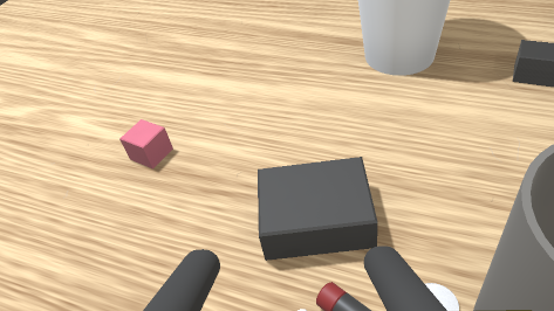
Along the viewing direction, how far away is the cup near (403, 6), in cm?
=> Roughly 33.4 centimetres
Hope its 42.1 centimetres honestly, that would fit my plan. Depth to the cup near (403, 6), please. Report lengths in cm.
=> Roughly 33.4 centimetres
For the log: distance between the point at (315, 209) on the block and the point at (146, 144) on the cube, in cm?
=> Roughly 13.7 centimetres
